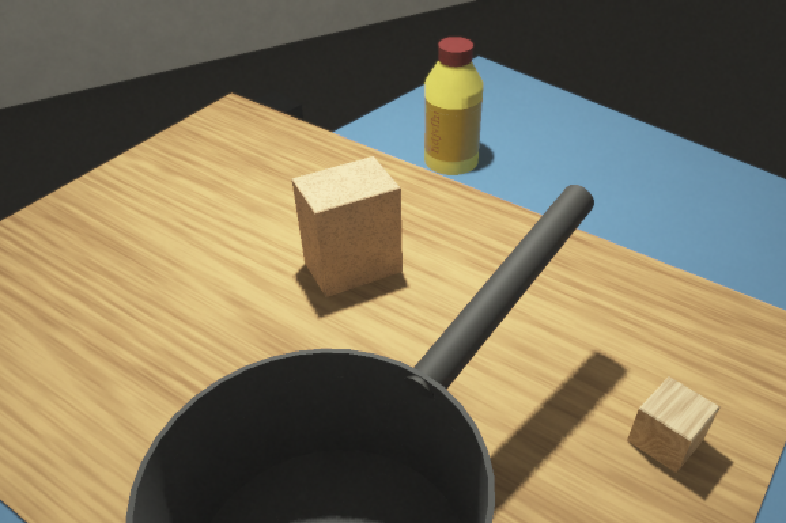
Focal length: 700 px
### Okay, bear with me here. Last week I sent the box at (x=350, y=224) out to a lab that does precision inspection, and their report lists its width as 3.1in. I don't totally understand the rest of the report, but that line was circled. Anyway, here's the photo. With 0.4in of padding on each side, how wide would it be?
It works out to 3.9in.

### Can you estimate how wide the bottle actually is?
2in

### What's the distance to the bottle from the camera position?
The camera is 24.1in from the bottle.

